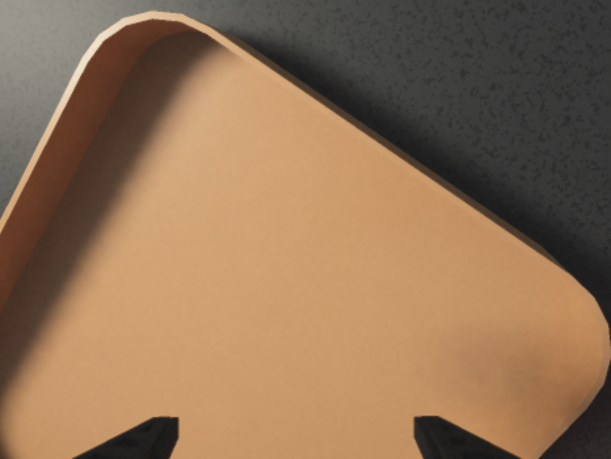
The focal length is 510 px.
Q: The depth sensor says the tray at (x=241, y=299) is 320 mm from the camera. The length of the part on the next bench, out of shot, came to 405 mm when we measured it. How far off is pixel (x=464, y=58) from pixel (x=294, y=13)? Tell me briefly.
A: Straight line: 95 mm.
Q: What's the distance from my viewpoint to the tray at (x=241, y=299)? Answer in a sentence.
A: That's 320 mm.
